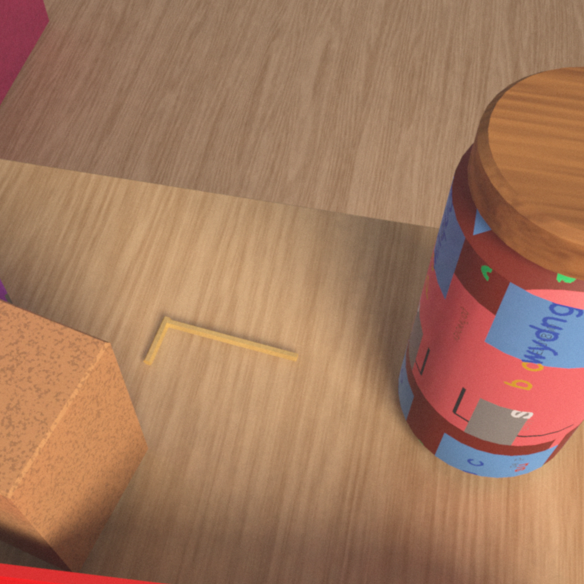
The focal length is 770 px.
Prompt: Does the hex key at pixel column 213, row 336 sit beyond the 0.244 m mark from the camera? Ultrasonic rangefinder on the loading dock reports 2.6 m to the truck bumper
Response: yes

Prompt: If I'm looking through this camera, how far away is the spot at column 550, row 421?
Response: 0.221 m

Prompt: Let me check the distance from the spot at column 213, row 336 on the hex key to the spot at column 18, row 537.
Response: 0.098 m

